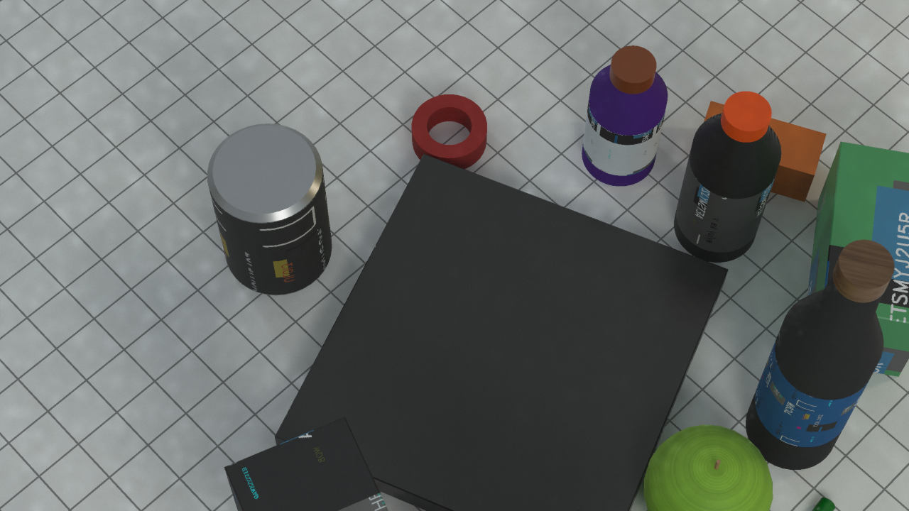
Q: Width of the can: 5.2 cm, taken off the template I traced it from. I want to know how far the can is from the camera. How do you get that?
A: Actual size ~ 5.2 cm (your figure)
Opposite edges: (217, 221), (326, 196)
Size in pixels = sqrt((326 - 217)**2 + (221 - 196)**2) = 112 px
Focal length ~ 1720 px
Distance = focal length * actual size / size in pixels = 1720 * 5.2 / 112 = 79.9 cm
